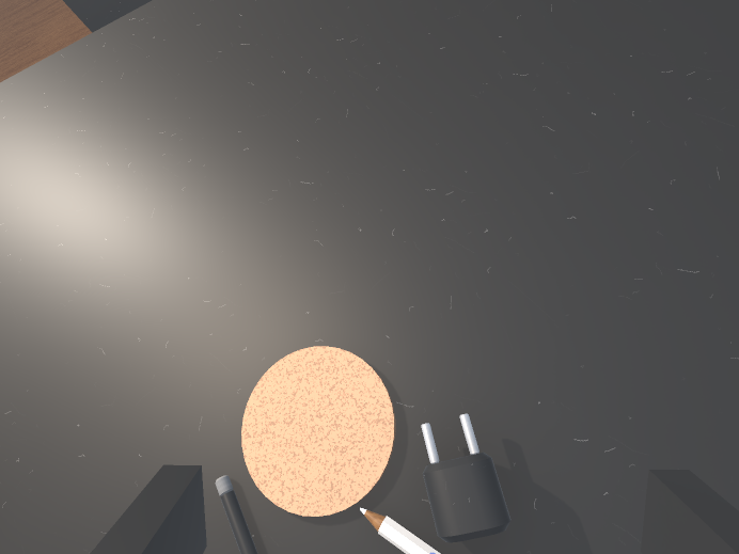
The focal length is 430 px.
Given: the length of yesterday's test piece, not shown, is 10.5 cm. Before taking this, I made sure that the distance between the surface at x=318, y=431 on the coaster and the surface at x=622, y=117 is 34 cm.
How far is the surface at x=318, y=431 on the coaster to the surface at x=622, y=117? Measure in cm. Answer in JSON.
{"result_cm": 34}
